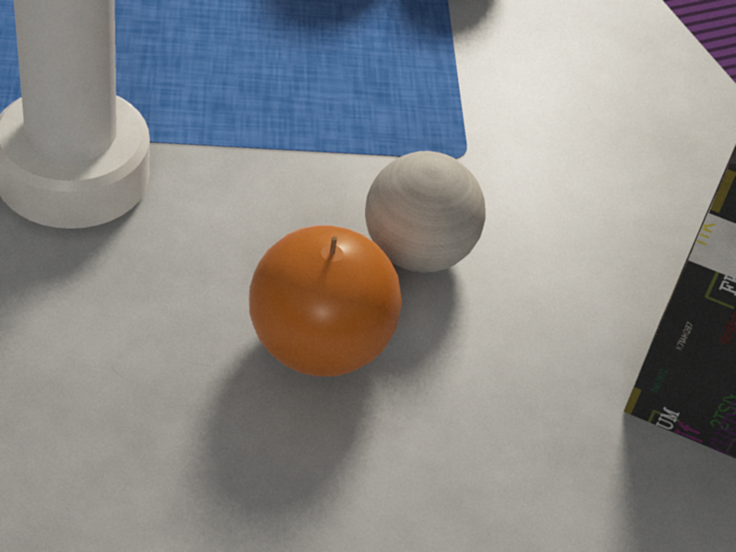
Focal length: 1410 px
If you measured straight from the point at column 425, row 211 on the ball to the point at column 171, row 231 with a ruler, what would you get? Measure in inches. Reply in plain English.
Around 5.5 inches.
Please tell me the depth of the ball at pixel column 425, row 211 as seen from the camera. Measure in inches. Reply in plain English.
27.7 inches or so.
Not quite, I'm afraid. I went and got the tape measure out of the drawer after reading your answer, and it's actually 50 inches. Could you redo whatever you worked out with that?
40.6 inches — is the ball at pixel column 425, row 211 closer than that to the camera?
no
